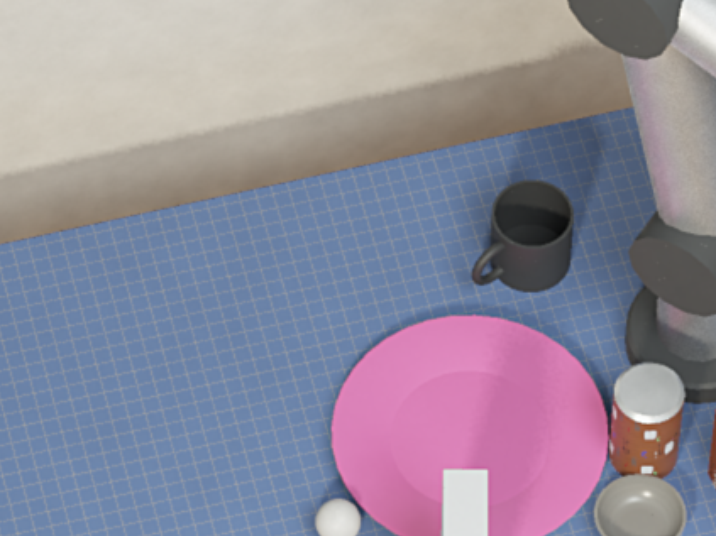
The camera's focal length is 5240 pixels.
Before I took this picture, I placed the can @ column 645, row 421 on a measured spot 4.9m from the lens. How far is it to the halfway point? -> 2.45m.
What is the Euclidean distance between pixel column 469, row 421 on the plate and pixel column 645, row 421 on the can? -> About 0.21m.
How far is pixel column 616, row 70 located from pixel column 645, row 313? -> About 0.44m.
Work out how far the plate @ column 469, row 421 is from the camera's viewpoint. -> About 5.03m.
